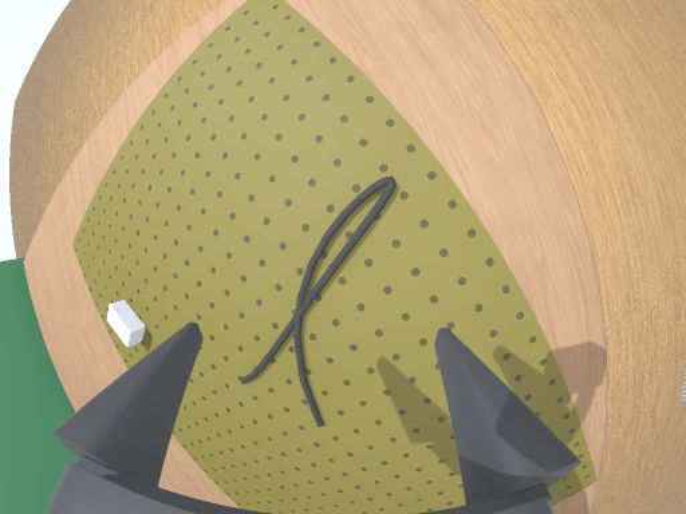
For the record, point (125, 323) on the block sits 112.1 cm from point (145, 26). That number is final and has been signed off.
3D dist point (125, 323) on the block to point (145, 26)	112.1 cm
